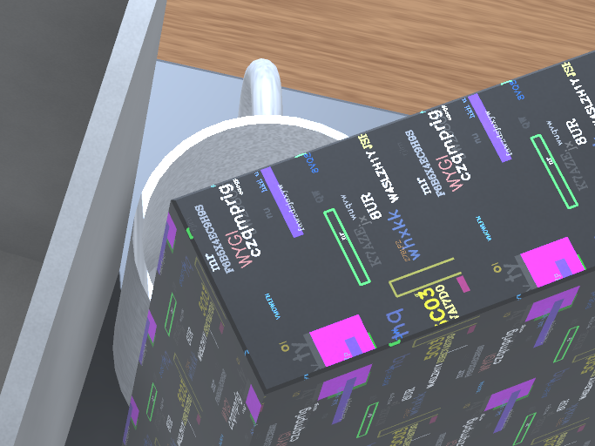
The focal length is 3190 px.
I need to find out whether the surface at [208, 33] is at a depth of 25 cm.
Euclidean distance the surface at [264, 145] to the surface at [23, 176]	8 cm
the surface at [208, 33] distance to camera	198 cm
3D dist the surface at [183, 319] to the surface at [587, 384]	12 cm
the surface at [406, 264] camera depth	74 cm
